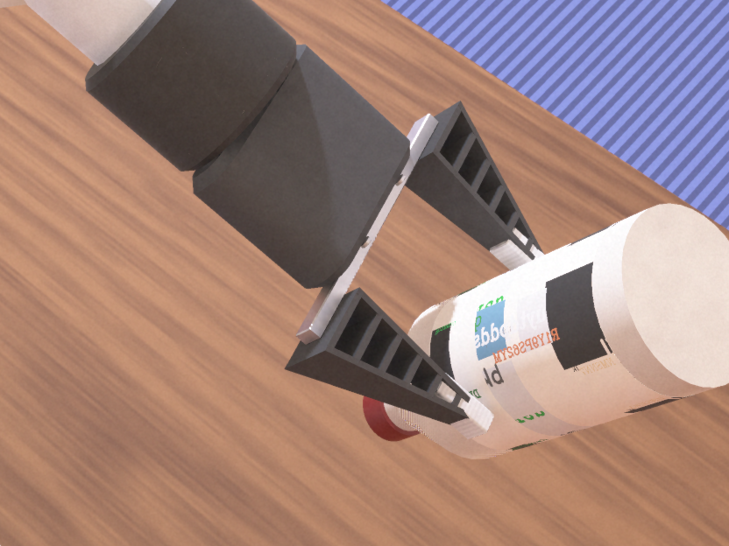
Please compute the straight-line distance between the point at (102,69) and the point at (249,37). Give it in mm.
53
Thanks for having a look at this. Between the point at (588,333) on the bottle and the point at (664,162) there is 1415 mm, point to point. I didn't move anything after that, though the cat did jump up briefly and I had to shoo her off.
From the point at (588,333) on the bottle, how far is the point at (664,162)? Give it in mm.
1415
